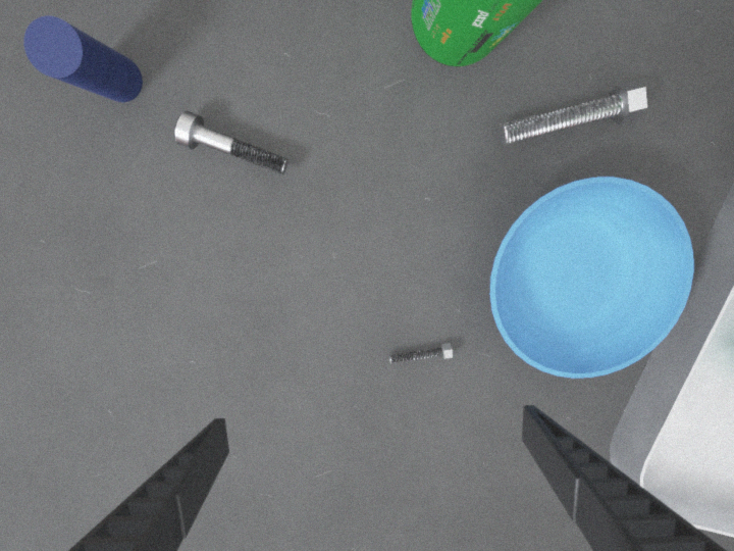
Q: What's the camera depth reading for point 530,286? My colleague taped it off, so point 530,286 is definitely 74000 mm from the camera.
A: I think there's been a mix-up: it looks like 253 mm, not 74000 mm.
